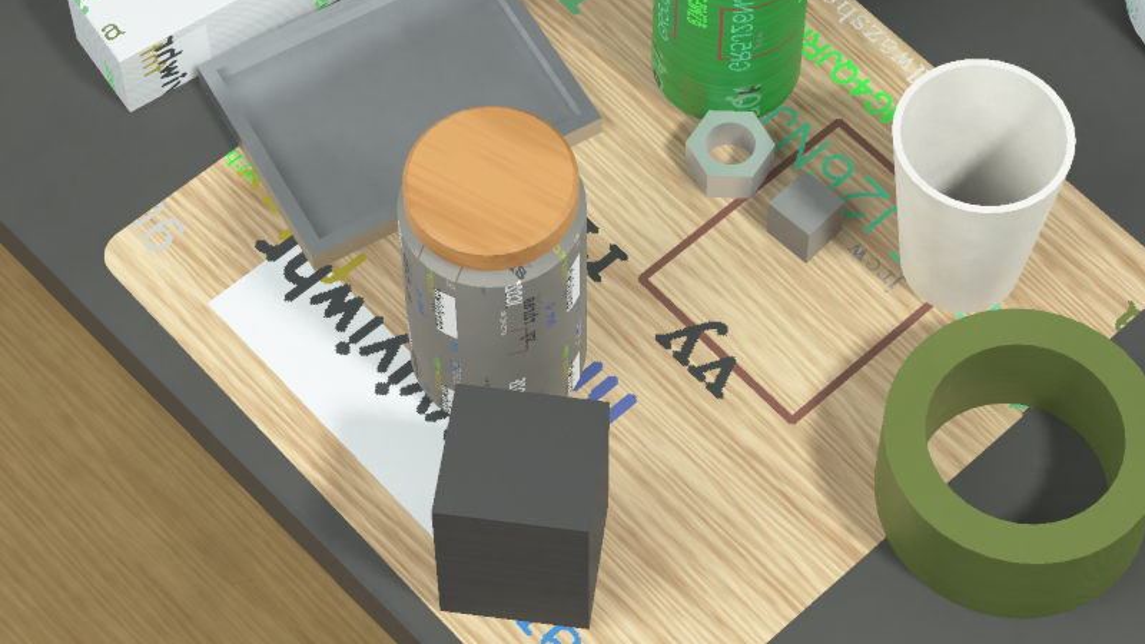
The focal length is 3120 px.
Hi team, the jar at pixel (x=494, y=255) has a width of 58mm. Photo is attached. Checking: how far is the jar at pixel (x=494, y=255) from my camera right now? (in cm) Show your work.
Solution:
True size ≈ 5.8 cm (given)
Opposite edges: (403, 265), (585, 248)
Size in the image = √((585 - 403)² + (265 - 248)²) = 183 px
Depth = focal length · true size / size in the image = 3120 · 5.8 / 183 = 98.9 cm
